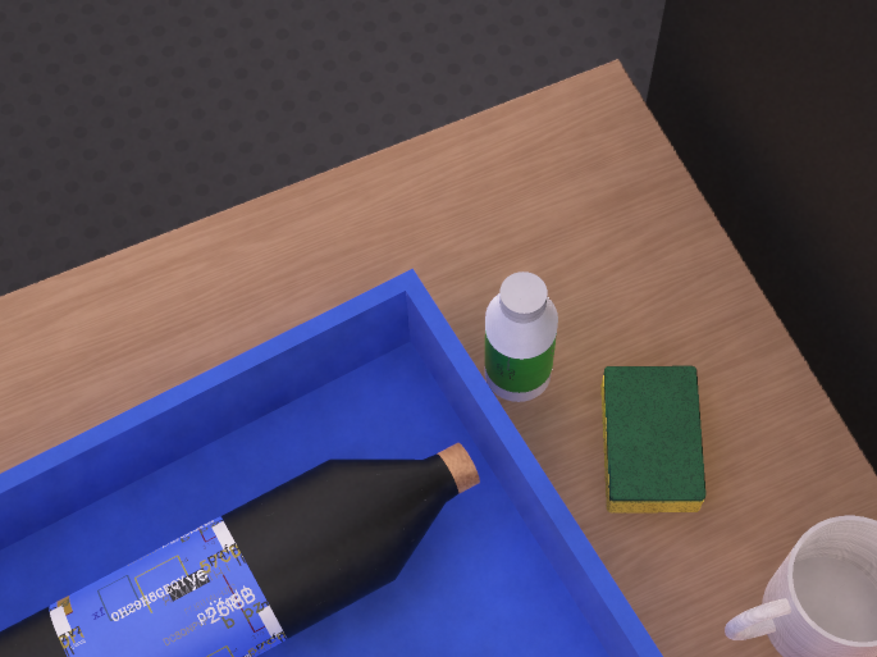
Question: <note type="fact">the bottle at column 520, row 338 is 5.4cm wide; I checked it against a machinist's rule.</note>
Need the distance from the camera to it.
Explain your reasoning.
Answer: Physical size = 5.4 cm (given)
Edge pixels: (486, 335), (555, 337)
Apparent size = √((555 - 486)² + (337 - 335)²) = 69 px
Focal length ≈ 1300 px
Depth = focal length · physical size / apparent size = 1300 · 5.4 / 69 = 101.7 cm
